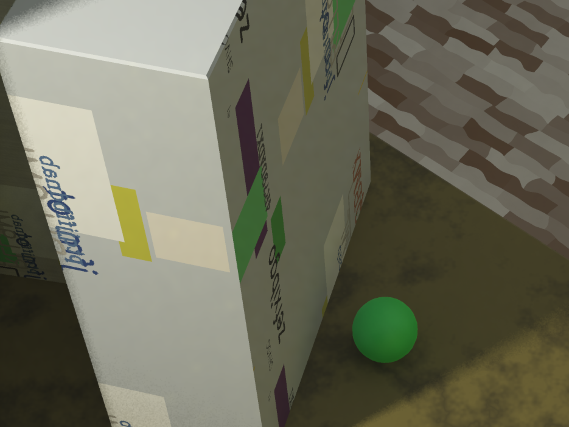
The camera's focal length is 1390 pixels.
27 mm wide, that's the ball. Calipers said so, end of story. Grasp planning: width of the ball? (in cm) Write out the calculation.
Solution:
Actual span: about 2.7 cm (from the question)
There's nothing to calculate: the width is 2.7 cm.
